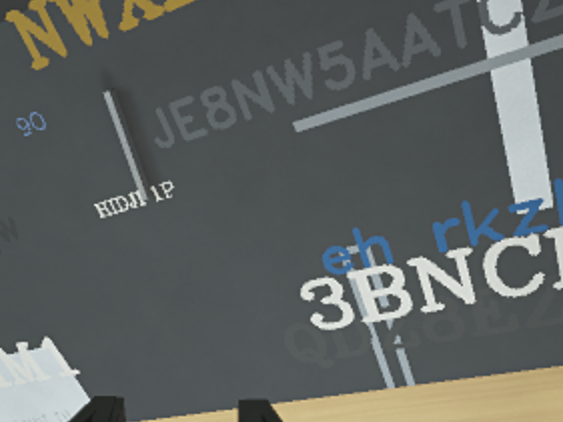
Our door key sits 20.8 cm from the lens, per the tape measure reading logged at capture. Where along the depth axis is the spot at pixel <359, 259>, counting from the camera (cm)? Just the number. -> 18.7
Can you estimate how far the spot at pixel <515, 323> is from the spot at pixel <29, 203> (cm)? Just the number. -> 17.3
